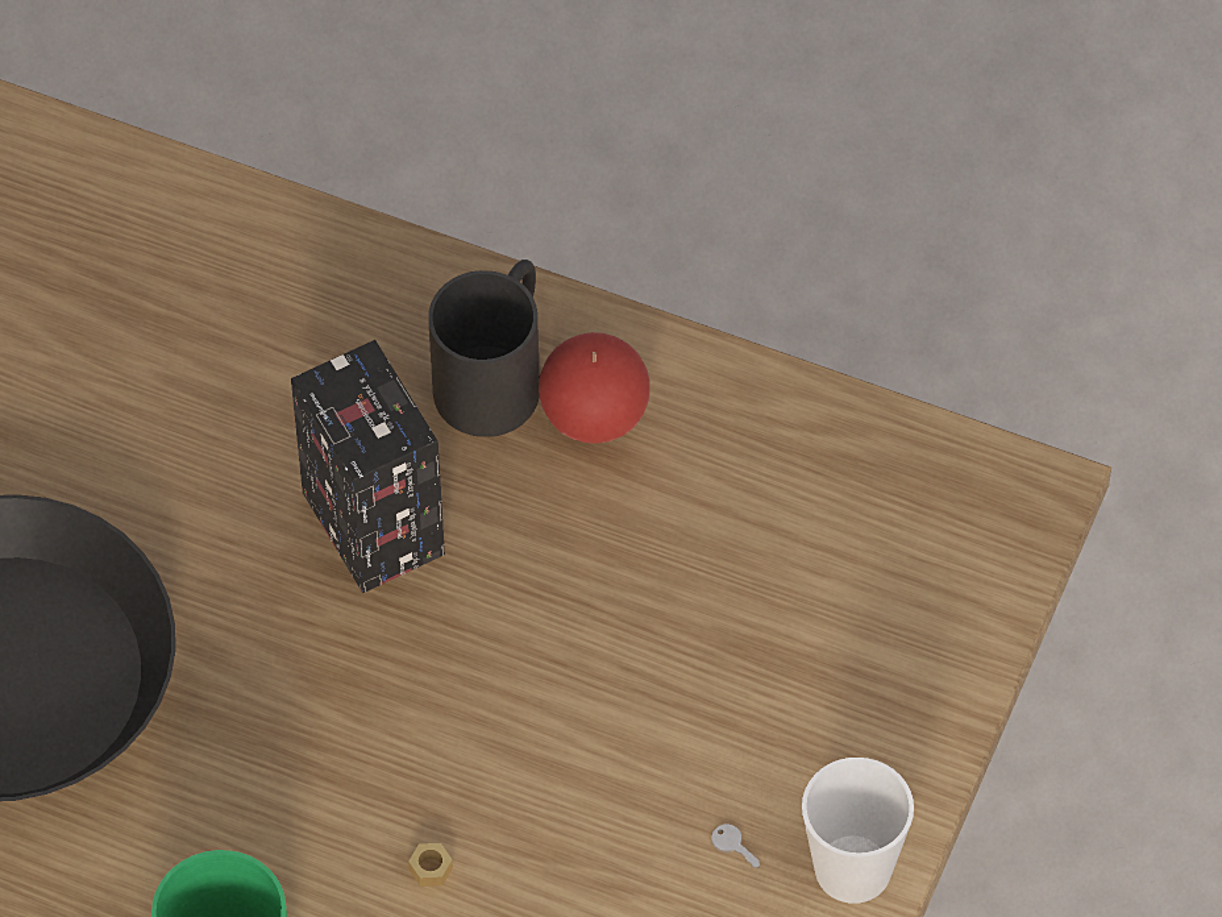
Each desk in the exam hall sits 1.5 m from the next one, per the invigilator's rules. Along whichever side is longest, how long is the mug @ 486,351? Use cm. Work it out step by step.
Distance ≈ 394.6 cm
Edges: (480, 270), (489, 436)
Size in pixels = √((489 − 480)² + (436 − 270)²) = 166 px
Focal length ≈ 5620 px
Real size = distance × size in pixels / focal length = 394.6 × 166 / 5620 = 11.7 cm
